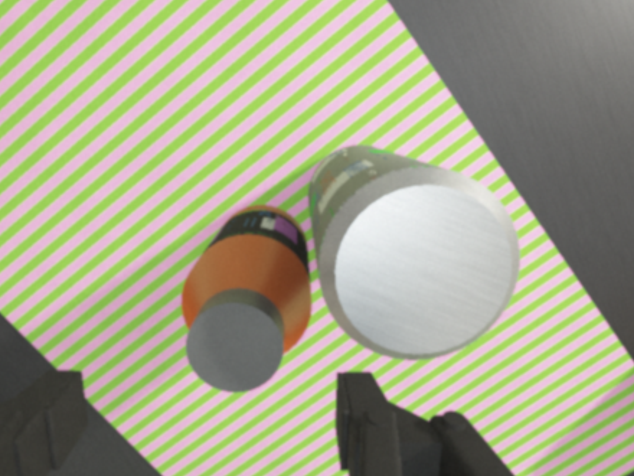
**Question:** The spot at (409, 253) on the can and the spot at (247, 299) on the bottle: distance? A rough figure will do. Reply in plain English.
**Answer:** Just about 2 inches.

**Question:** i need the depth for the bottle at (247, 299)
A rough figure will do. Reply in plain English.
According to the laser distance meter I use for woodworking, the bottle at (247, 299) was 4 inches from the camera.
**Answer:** 4 inches.

